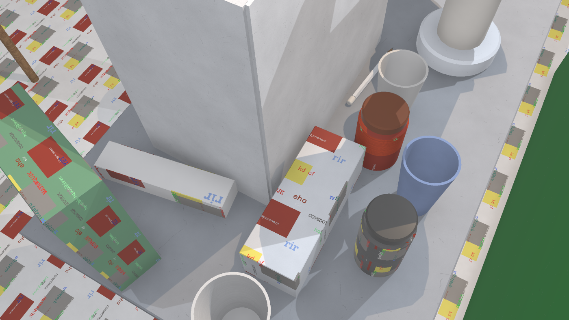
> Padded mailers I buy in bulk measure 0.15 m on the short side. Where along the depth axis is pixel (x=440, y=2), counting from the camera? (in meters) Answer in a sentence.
It's roughly 0.85 m from the lens.
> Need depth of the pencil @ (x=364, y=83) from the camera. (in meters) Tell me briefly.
Roughly 0.757 m from the viewpoint.
